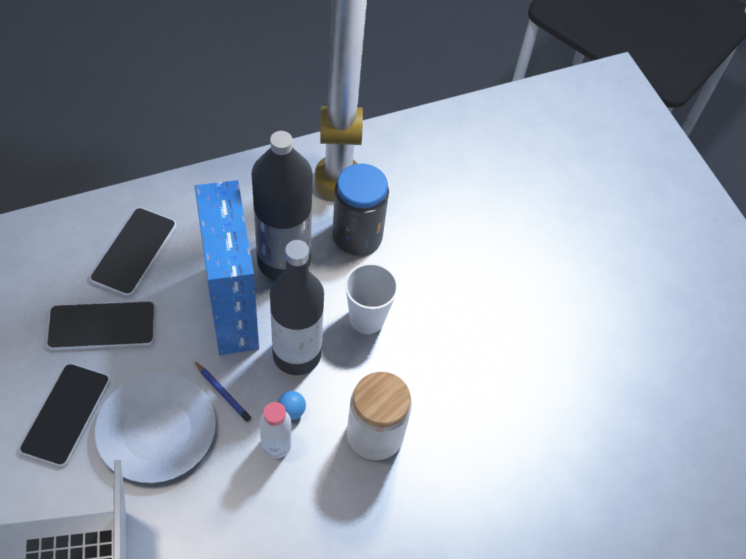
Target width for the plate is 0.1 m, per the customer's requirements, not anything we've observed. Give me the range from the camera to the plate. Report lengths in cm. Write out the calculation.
True size ~ 17.0 cm
Edges: (95, 427), (214, 427)
Size in pixels = 214 - 95 = 119 px
Focal length ~ 950 px
Distance from the camera = focal length * true size / size in pixels = 950 * 17.0 / 119 = 135.7 cm
